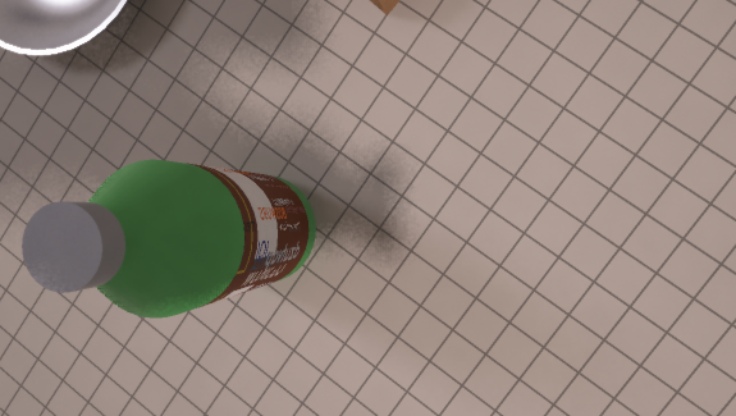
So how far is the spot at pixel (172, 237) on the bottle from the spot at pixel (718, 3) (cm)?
30.3 cm.
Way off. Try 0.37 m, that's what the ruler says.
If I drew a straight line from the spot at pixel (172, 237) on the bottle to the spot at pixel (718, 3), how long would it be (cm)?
37 cm.
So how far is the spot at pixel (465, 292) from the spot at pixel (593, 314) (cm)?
8.7 cm.
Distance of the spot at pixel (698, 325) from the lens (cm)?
41.4 cm.
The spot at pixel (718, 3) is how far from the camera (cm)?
41.2 cm.
